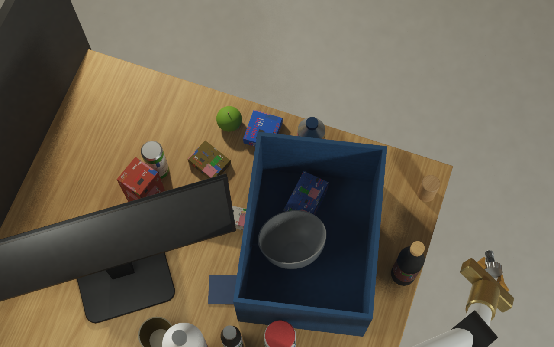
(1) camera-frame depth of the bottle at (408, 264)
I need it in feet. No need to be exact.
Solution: The depth of the bottle at (408, 264) is 6 feet.
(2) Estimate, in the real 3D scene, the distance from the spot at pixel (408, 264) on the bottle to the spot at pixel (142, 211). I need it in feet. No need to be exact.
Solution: As the crow flies, the spot at pixel (408, 264) on the bottle to the spot at pixel (142, 211) is 2 feet.
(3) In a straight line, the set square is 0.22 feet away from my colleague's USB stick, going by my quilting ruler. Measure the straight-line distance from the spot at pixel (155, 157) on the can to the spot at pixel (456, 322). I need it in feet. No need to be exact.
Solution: As the crow flies, the spot at pixel (155, 157) on the can to the spot at pixel (456, 322) is 4 feet.
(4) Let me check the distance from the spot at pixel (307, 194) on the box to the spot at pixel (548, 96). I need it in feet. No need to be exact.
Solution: From the spot at pixel (307, 194) on the box to the spot at pixel (548, 96) it is 5 feet.
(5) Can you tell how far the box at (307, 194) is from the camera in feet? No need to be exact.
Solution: The box at (307, 194) is at a depth of 7 feet.
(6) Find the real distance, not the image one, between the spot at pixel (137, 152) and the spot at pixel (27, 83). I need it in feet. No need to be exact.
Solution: The straight-line distance between the spot at pixel (137, 152) and the spot at pixel (27, 83) is 1 foot.
